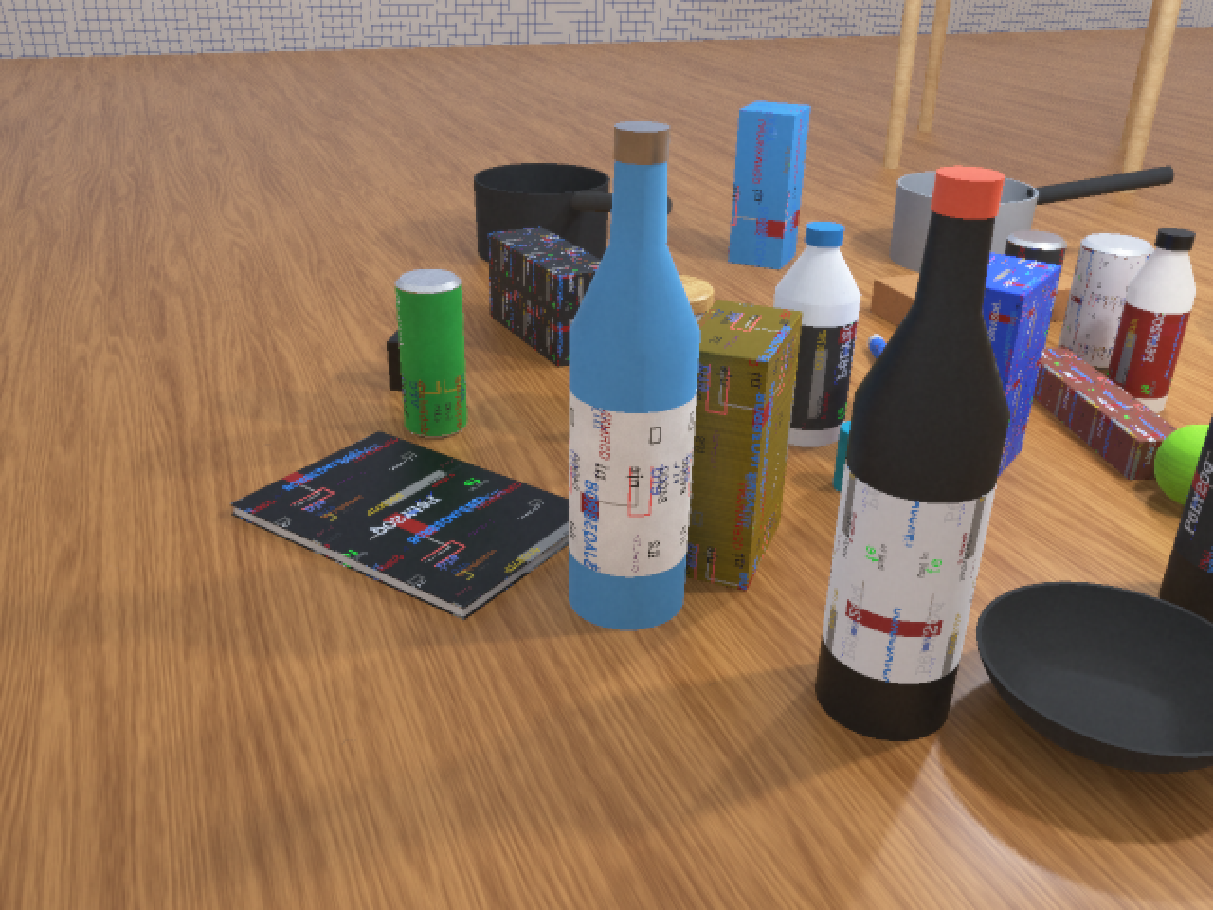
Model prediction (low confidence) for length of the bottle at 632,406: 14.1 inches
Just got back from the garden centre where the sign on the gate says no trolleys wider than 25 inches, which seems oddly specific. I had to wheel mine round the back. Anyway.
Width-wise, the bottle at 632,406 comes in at 2.8 inches.
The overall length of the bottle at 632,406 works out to 11.9 inches.
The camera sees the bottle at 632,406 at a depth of 24.3 inches.
